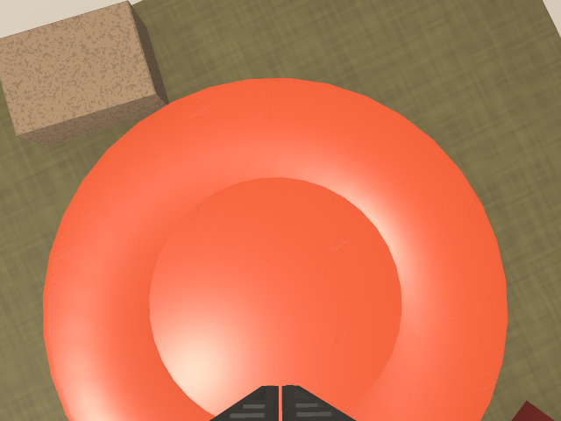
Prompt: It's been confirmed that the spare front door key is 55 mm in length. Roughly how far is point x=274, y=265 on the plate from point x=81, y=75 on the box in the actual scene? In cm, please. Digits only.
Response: 13.7

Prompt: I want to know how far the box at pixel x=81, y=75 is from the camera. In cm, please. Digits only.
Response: 18.3

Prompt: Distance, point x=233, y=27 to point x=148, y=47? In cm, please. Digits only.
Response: 4.9

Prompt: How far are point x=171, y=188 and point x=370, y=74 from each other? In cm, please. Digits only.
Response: 12.8

